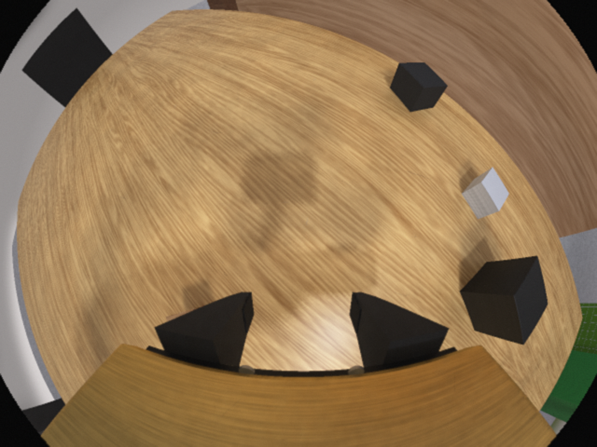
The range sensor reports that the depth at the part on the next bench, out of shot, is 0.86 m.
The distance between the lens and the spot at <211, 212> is 0.185 m.
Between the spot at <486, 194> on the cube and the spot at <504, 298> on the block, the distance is 0.101 m.
